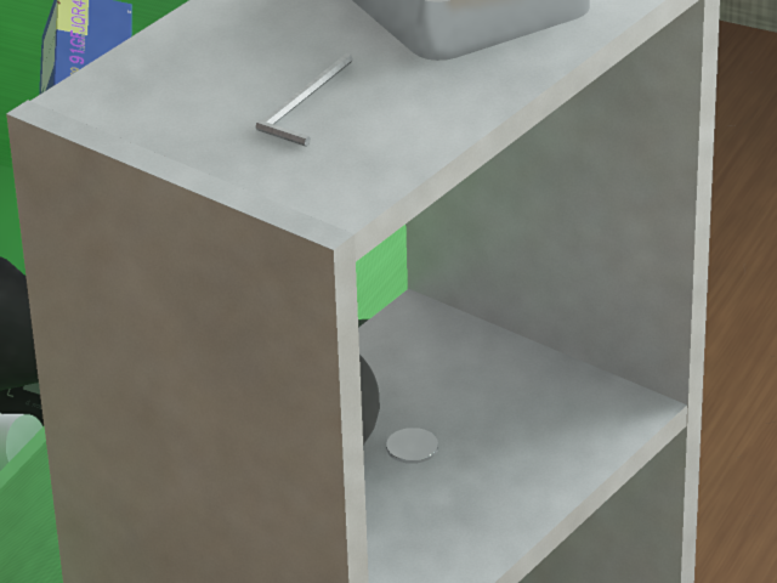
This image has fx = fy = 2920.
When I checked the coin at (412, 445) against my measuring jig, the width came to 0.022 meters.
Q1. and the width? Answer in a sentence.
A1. The coin at (412, 445) has a width of 0.022 meters.

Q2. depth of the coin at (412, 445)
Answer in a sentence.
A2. Measured from the camera, the coin at (412, 445) is 1.26 meters away.

